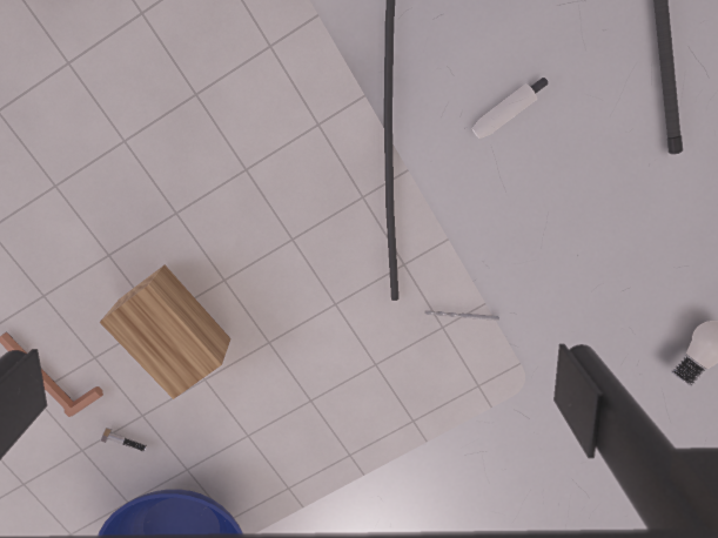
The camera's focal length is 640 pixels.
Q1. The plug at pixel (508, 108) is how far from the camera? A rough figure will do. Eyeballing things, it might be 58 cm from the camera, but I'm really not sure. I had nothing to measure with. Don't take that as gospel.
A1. 39 cm

